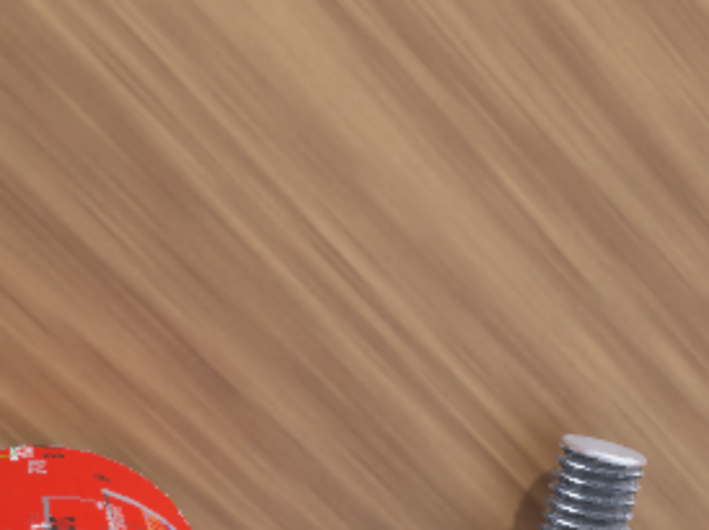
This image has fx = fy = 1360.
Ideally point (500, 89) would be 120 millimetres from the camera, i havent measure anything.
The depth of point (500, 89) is 297 millimetres.
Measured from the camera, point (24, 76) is 273 millimetres away.
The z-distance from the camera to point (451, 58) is 294 millimetres.
